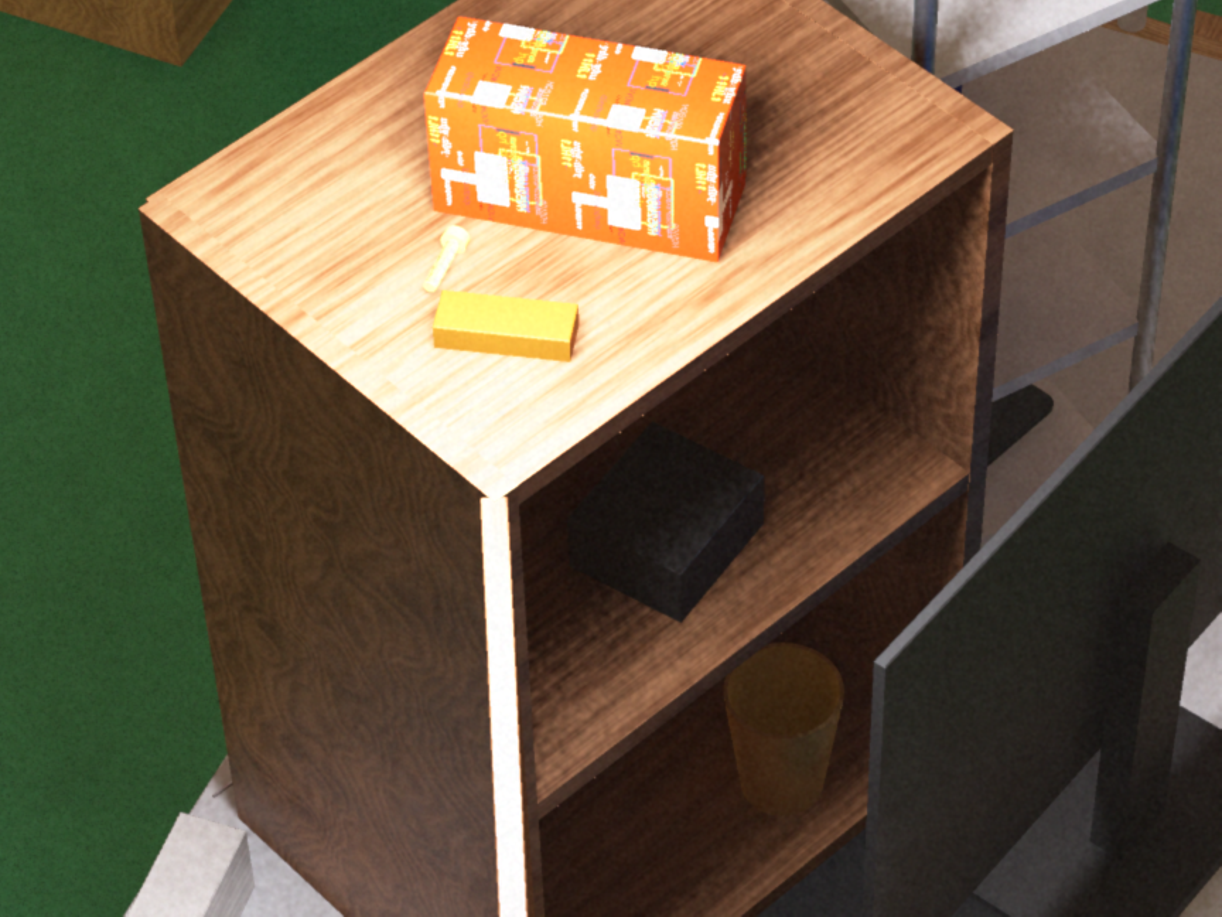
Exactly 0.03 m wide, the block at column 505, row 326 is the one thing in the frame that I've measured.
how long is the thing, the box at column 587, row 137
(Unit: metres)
About 0.17 m.
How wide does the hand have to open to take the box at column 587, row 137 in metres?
About 0.1 m.
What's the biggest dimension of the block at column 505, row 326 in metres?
About 0.07 m.
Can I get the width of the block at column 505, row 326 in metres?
0.03 m.
